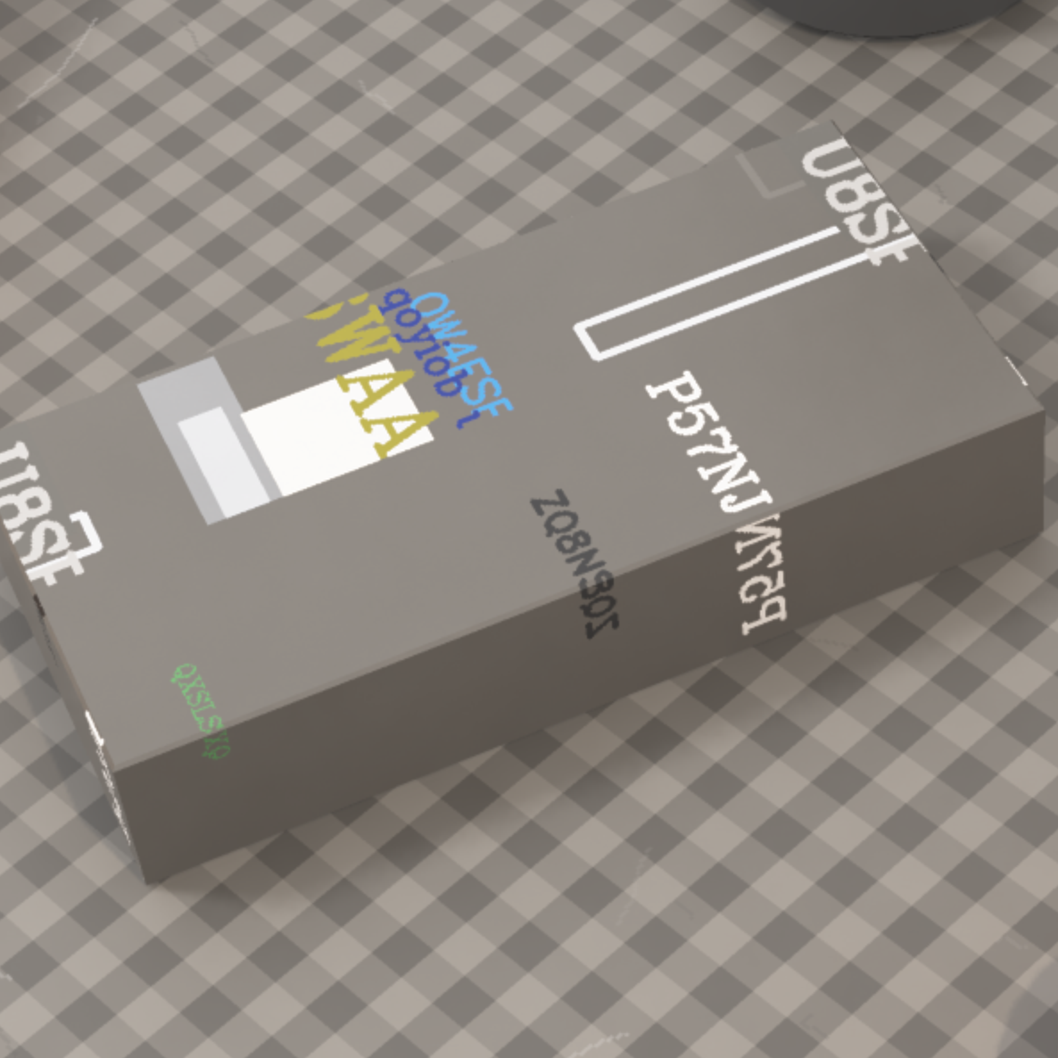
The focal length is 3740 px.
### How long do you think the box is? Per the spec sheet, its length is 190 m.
It looks closer to 191mm, so I'd double-check that 190 m.

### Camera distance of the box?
709mm.

